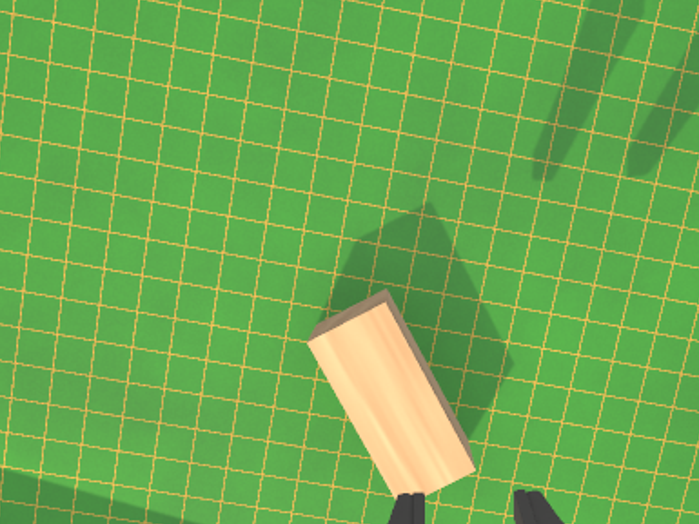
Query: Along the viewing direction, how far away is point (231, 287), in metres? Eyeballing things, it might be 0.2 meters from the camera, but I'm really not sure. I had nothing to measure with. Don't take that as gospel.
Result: 0.186 meters.
